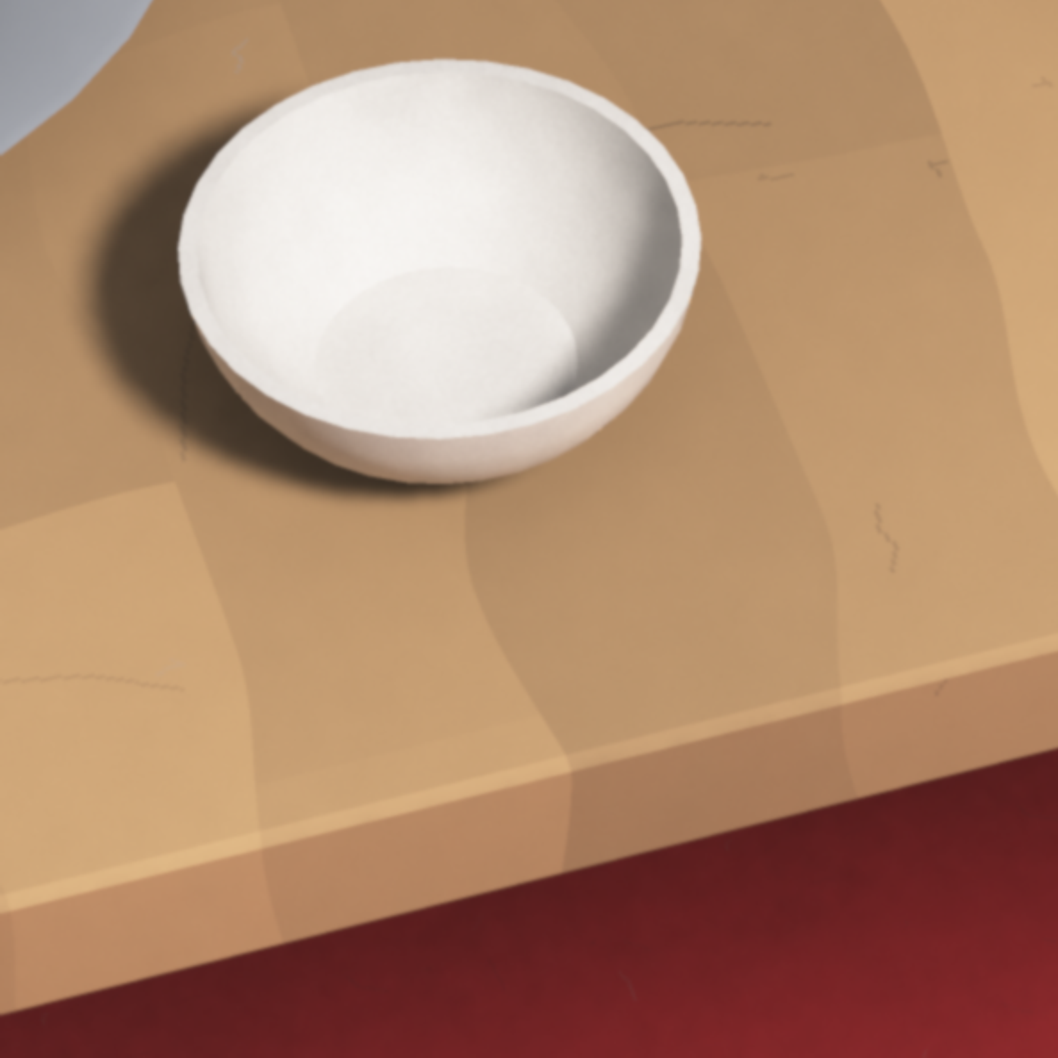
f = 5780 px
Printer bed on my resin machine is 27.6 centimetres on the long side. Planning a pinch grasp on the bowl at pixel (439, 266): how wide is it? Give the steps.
Depth ~ 95.5 cm
Endpoints: (181, 271), (696, 271)
Size in pixels = 696 - 181 = 515 px
True size = depth * size in pixels / focal length = 95.5 * 515 / 5780 = 8.5 cm
